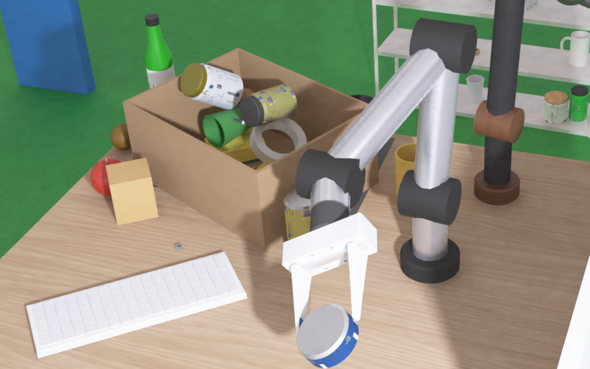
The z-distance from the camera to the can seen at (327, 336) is 1.42 metres.
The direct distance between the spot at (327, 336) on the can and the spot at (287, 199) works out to 0.45 metres.
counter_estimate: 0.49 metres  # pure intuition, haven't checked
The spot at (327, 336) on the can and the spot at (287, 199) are 0.45 metres apart.
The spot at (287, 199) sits 1.83 metres from the camera.
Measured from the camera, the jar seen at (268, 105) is 2.02 metres away.
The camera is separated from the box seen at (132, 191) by 1.99 metres.
